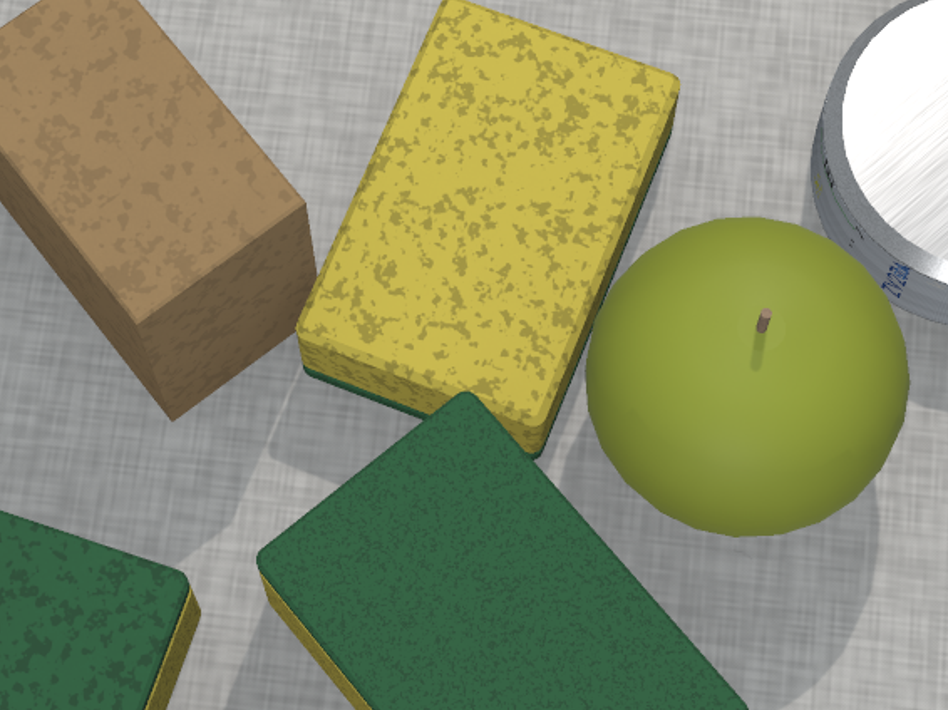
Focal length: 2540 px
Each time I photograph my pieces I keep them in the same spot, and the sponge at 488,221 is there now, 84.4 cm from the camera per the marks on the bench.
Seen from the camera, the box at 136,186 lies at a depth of 78.9 cm.
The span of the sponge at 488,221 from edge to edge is 9 cm.
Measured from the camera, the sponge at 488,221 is 84.4 cm away.
